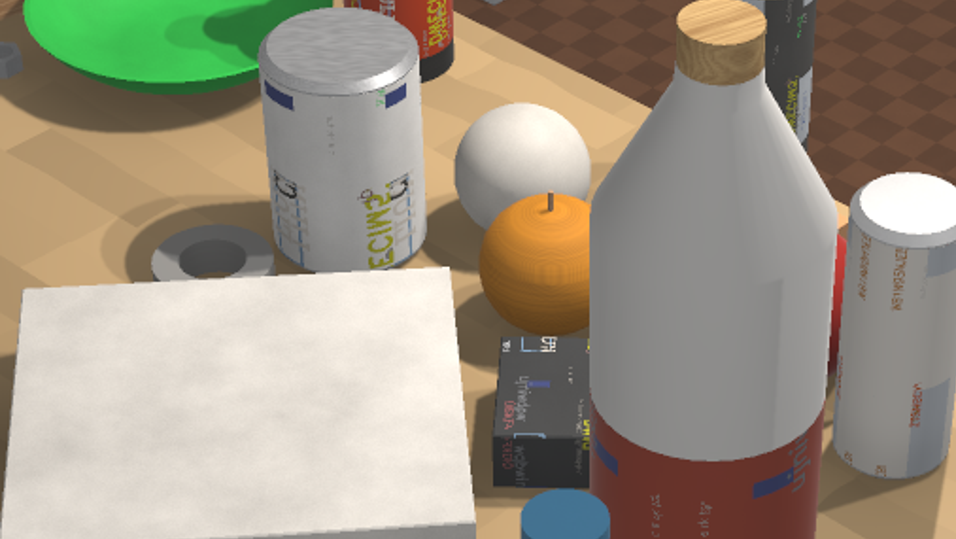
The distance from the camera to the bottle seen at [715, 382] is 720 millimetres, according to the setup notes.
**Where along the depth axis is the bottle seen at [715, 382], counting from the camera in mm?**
720 millimetres

